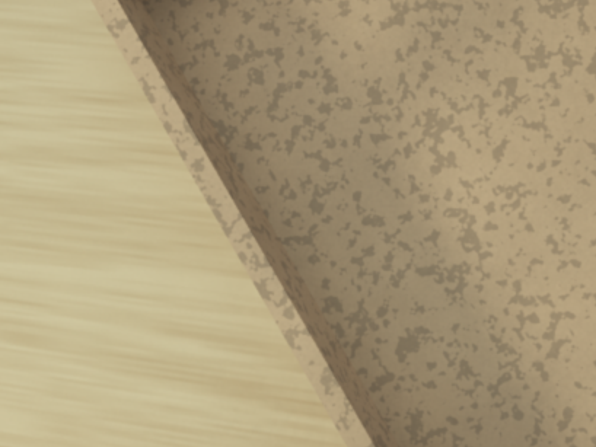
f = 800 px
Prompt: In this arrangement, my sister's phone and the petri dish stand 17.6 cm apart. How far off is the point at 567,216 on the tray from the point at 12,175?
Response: 12.9 cm.

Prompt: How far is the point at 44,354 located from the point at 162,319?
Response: 3.1 cm.

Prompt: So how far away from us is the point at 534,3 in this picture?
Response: 16.6 cm.

